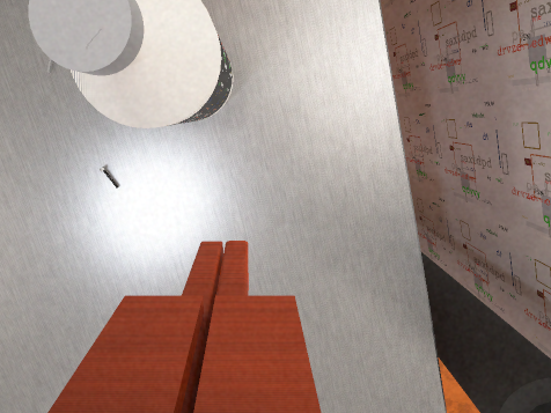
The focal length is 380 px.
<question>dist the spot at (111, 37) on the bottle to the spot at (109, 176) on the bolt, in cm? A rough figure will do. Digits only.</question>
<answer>23</answer>
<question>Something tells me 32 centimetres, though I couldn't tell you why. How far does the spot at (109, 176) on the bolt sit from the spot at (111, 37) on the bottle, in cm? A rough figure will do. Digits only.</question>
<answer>23</answer>
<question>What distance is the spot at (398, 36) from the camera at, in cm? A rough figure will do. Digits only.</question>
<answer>71</answer>
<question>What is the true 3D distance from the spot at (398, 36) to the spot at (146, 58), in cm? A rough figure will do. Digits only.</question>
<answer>69</answer>
